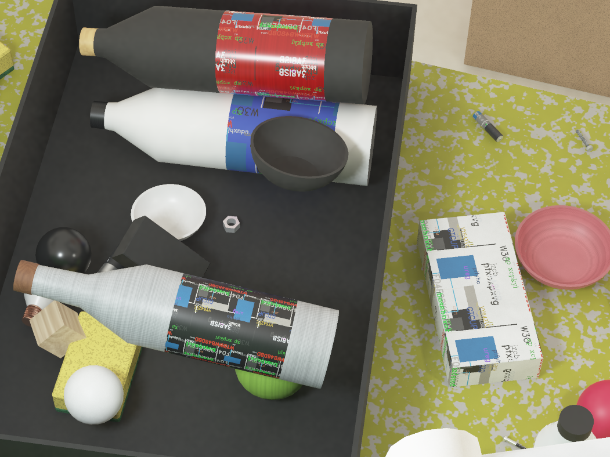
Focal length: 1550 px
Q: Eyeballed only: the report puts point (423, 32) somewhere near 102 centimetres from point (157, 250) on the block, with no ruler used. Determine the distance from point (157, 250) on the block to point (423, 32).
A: ~144 centimetres
